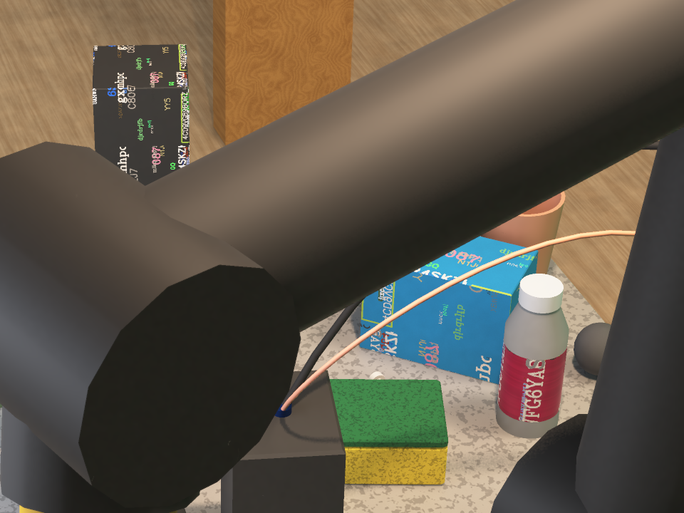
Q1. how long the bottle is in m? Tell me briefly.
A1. Probably 0.12 m.

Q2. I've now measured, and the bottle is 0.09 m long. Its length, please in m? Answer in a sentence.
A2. It's 0.09 m long.

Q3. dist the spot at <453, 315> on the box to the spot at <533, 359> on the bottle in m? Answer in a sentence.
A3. I get 0.07 m.

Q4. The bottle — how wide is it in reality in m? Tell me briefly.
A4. 0.03 m

